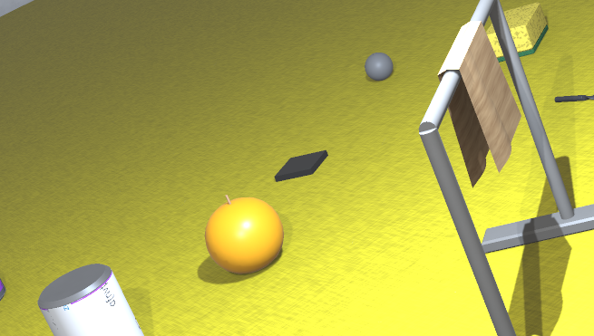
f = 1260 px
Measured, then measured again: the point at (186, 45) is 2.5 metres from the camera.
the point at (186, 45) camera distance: 2.5 metres
